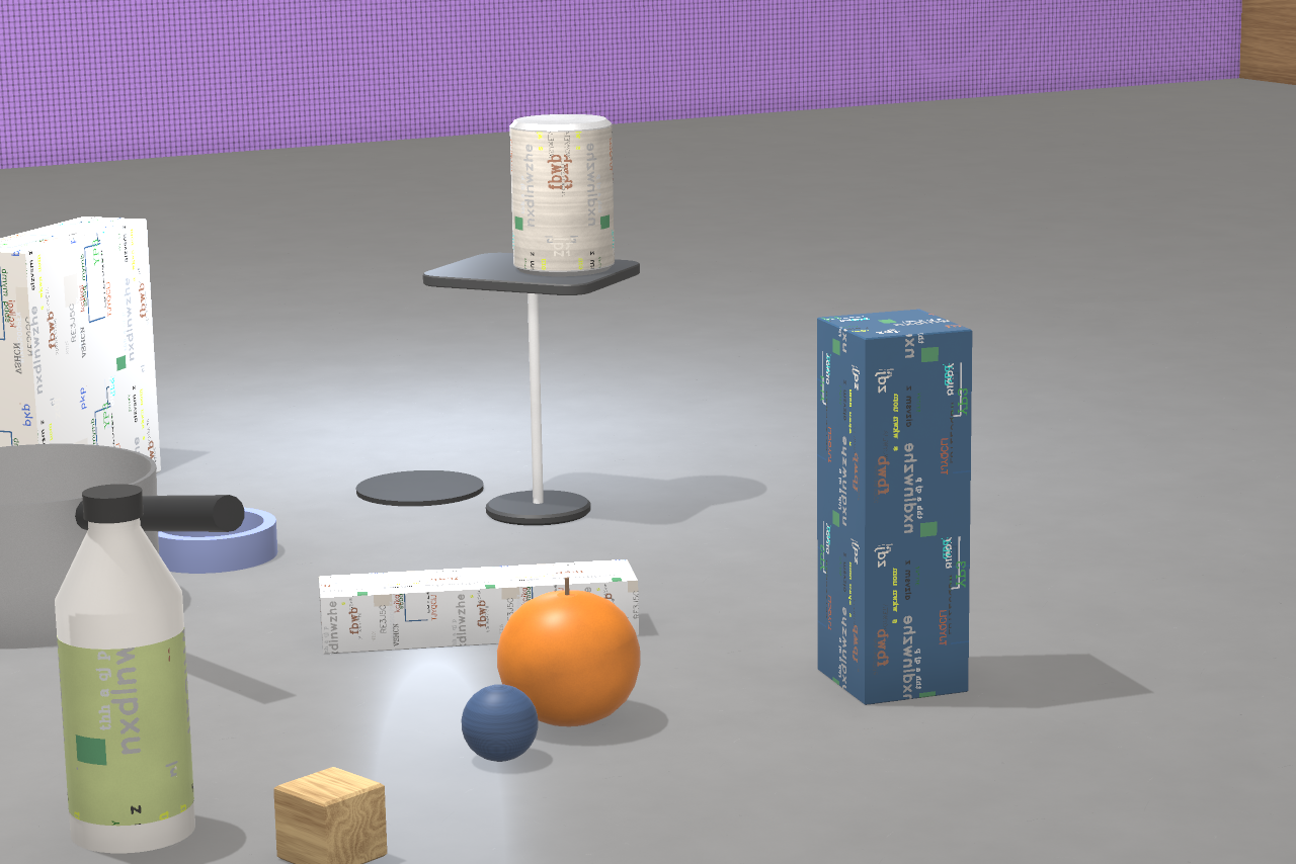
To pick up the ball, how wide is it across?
0.04 m
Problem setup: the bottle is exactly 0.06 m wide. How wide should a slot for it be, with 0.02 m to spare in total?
0.08 m
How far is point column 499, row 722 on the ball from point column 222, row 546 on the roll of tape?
0.44 m
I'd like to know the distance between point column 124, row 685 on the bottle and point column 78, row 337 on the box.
0.7 m
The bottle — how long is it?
0.18 m
